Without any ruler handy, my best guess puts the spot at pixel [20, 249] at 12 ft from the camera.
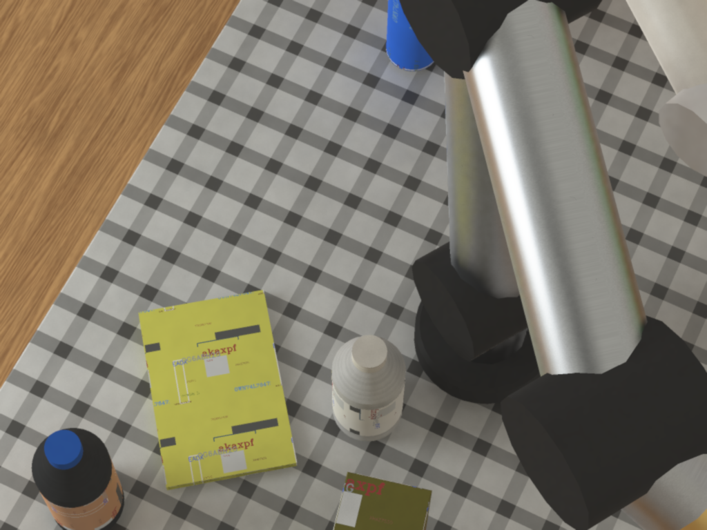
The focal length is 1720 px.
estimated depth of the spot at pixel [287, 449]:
5 ft
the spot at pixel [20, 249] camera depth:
9 ft
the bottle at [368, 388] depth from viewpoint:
5 ft
